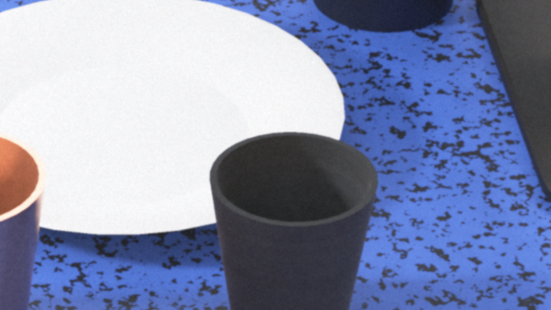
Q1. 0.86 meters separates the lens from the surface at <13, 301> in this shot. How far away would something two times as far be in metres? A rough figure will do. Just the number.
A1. 1.72

